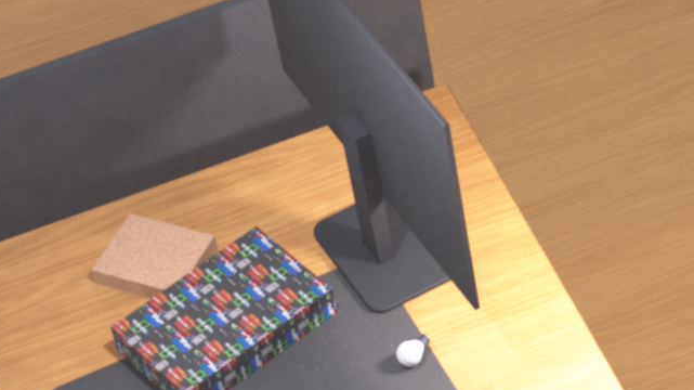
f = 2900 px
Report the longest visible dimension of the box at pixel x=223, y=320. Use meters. 0.29 m
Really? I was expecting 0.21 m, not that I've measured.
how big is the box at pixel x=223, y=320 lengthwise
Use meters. 0.29 m
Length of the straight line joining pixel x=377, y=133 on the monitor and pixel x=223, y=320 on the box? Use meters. 0.37 m
